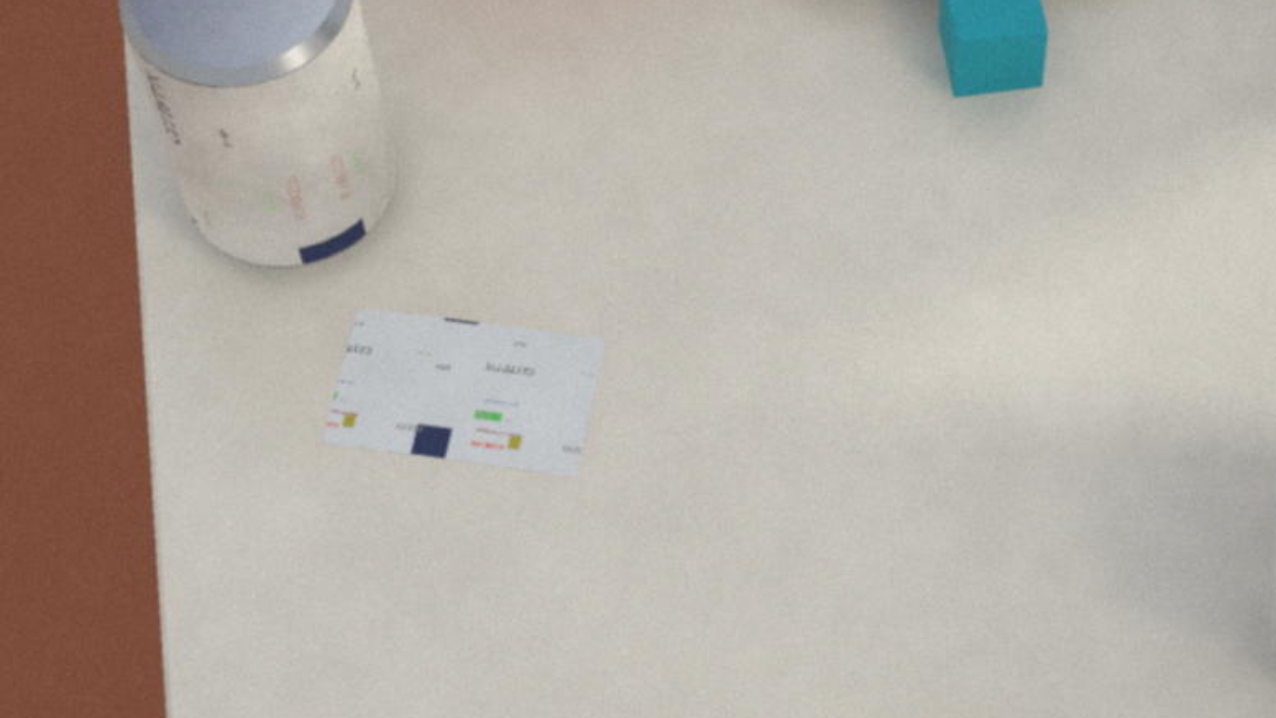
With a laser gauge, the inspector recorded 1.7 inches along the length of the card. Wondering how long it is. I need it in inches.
1.7 inches

